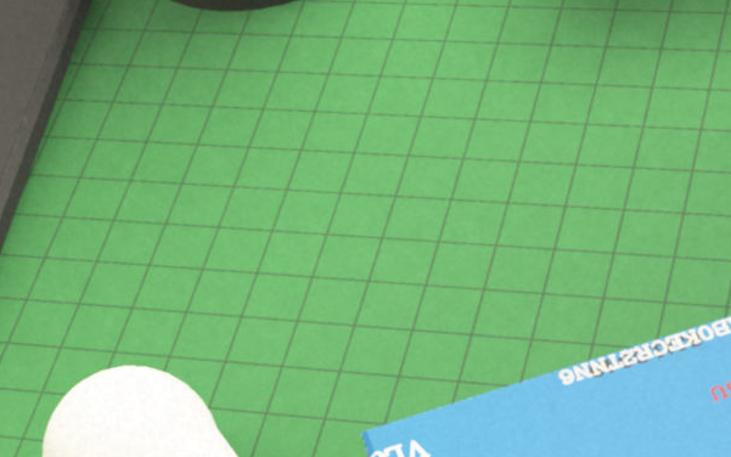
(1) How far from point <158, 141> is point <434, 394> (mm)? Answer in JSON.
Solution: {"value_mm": 92}
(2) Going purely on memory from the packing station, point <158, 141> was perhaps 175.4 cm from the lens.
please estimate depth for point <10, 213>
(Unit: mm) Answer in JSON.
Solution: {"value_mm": 469}
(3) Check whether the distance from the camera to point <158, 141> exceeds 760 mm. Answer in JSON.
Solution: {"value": false}
